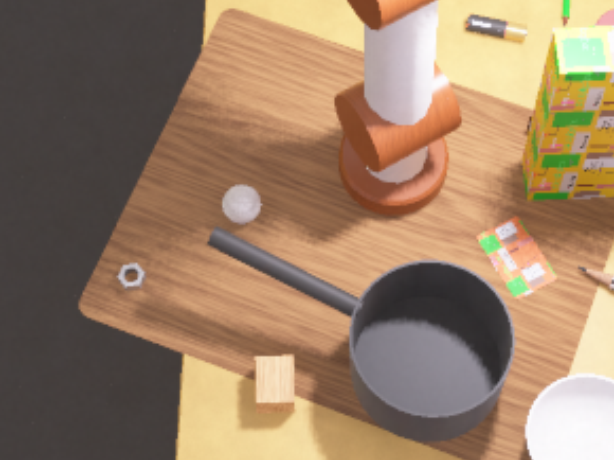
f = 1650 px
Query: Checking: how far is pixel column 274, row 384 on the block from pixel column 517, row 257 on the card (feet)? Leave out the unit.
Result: 1
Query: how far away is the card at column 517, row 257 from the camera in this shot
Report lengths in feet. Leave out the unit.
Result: 6
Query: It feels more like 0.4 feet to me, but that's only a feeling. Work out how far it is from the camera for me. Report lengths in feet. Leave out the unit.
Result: 6
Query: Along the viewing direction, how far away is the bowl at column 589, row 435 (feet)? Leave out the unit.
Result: 5.7
